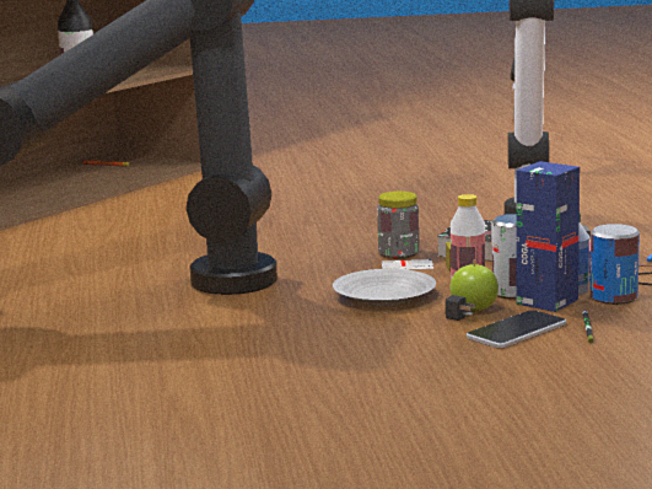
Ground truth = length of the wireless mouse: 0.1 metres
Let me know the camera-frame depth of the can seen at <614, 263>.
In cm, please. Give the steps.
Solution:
Physical span ~ 12.3 cm
Opposite edges: (615, 224), (615, 304)
Span in the image = 304 - 224 = 80 px
Focal length ~ 1440 px
Distance = focal length * physical span / span in the image = 1440 * 12.3 / 80 = 221.4 cm
